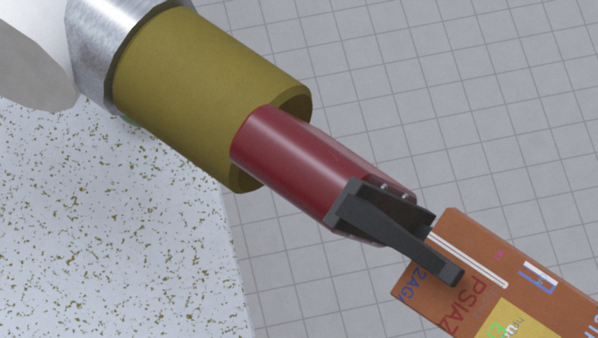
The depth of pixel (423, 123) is 1.975 m.
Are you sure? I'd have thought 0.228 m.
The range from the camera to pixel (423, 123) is 1.975 m.
